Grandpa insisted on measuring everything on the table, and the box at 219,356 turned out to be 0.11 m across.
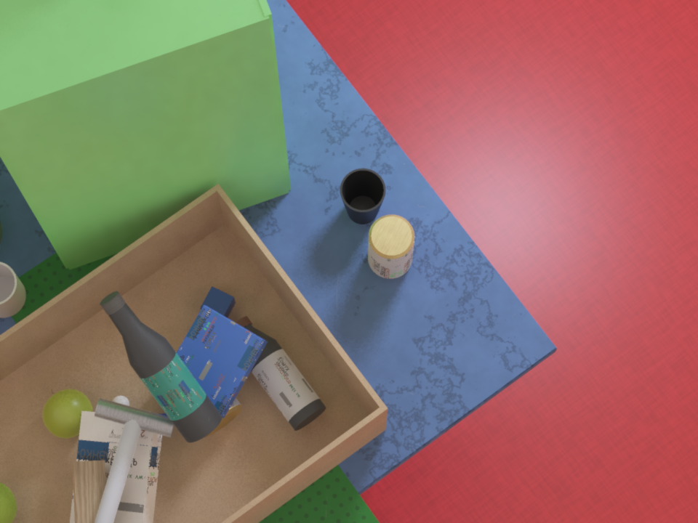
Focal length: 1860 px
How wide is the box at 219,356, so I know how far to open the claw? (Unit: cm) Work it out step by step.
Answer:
Physical span: about 11.0 cm (given)
There's nothing to calculate: the width is 11.0 cm.
